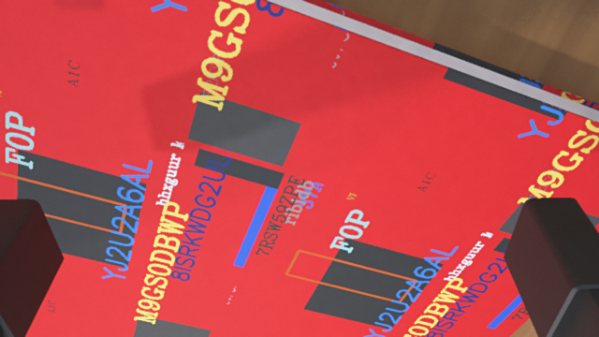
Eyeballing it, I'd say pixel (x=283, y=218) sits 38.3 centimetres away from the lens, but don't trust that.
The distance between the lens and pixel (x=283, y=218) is 14.4 centimetres.
